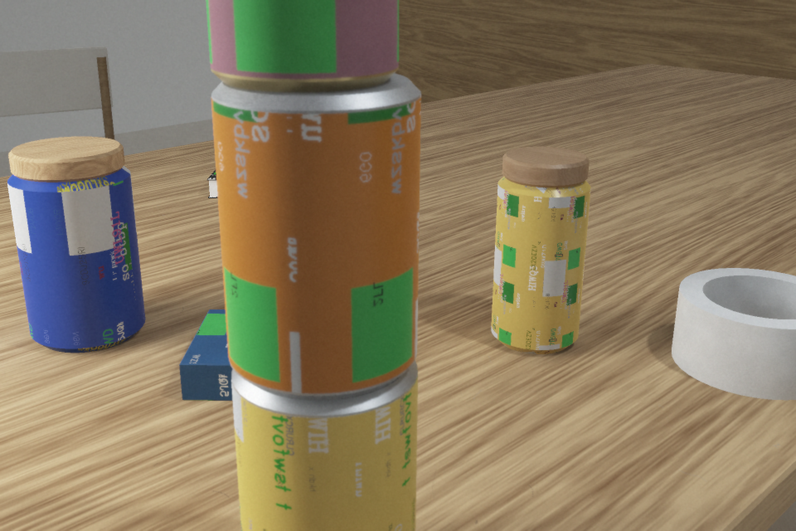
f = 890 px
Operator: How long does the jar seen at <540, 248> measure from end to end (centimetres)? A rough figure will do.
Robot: approx. 14 cm
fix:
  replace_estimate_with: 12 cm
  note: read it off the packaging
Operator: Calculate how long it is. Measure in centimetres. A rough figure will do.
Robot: 12 cm
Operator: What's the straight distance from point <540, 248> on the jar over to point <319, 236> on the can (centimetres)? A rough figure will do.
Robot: approx. 26 cm
